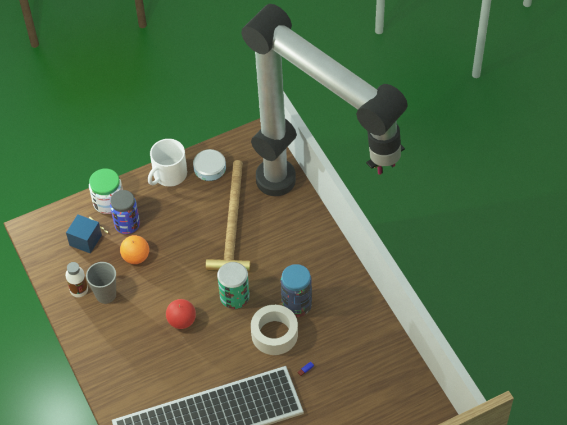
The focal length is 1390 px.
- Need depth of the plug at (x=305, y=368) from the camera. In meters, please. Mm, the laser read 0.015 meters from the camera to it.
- 0.015 meters can't be right. It looks like about 3.35 meters.
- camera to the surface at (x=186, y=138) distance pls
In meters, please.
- About 4.59 meters
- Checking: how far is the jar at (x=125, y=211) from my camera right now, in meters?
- About 3.51 meters
